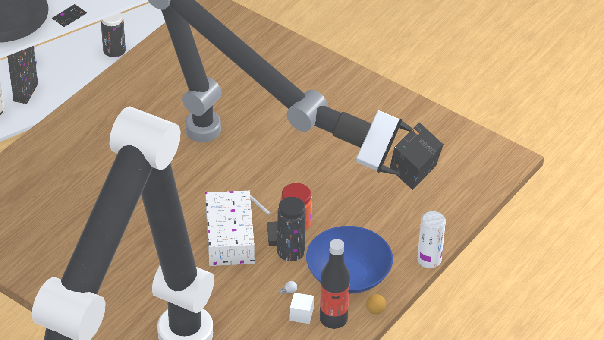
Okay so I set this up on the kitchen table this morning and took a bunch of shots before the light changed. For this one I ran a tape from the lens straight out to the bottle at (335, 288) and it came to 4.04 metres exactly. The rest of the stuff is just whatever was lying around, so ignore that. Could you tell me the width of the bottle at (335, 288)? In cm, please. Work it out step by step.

Depth ≈ 404.0 cm (given)
Endpoints: (321, 283), (349, 284)
Apparent size = sqrt((349 - 321)^2 + (284 - 283)^2) = 28 px
Focal length ≈ 1750 px
Physical size = depth * apparent size / focal length = 404.0 * 28 / 1750 = 6.5 cm
